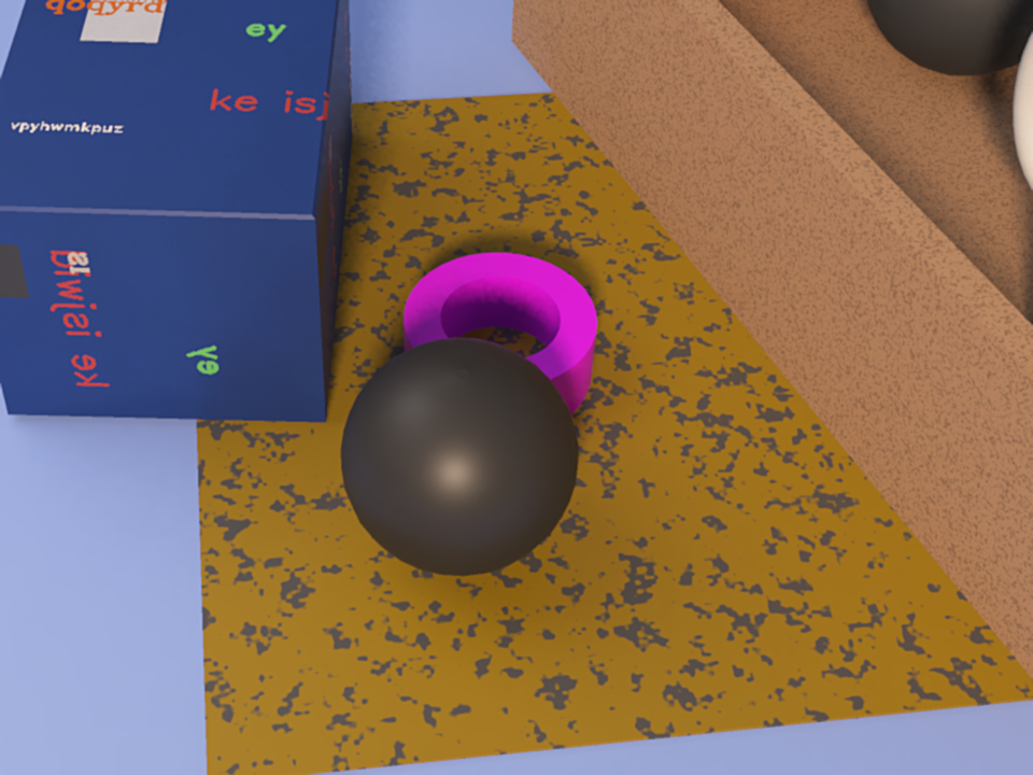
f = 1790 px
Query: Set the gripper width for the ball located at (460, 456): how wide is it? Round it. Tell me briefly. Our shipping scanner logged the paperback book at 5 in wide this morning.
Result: The physical width of the ball located at (460, 456) comes out to 2 in.
